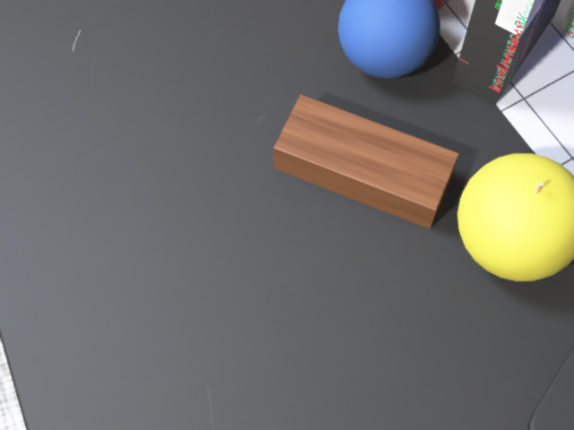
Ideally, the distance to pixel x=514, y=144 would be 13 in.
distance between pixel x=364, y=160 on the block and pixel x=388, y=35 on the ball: 3 in
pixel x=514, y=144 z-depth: 25 in
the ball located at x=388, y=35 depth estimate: 24 in
